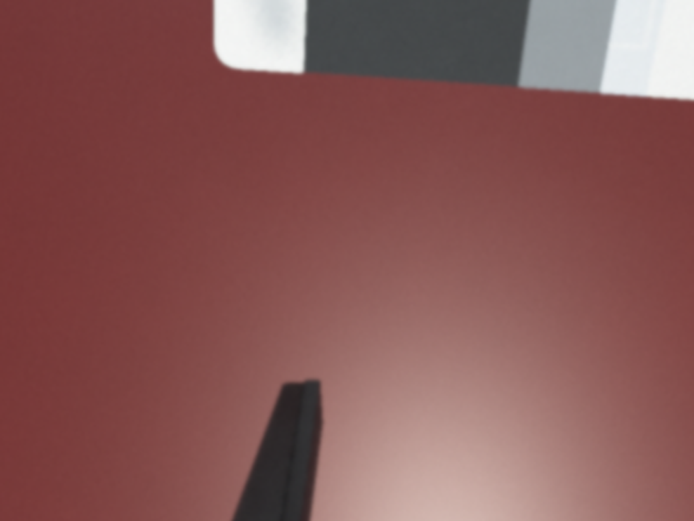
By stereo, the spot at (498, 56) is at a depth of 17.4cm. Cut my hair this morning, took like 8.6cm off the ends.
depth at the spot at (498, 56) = 17.4cm
